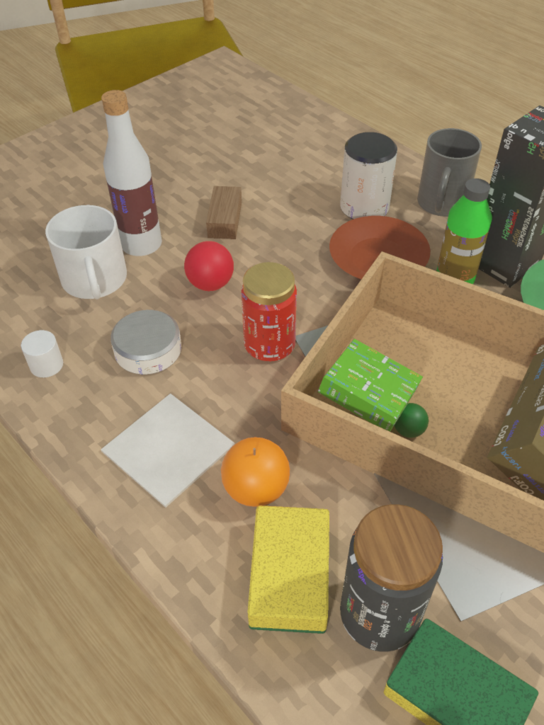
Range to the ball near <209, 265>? I'd say 96.4 cm.
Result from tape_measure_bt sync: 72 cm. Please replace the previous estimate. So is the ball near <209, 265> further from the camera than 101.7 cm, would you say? nope
